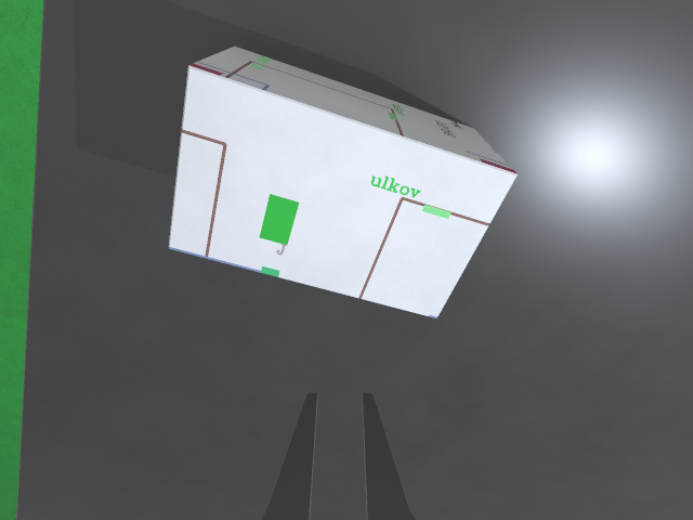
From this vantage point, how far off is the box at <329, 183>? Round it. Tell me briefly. Roughly 19 centimetres from the viewpoint.
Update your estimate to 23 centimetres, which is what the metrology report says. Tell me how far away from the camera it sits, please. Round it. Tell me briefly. Depth: 23 centimetres.
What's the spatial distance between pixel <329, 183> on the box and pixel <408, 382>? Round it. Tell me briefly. It comes to 29 centimetres.
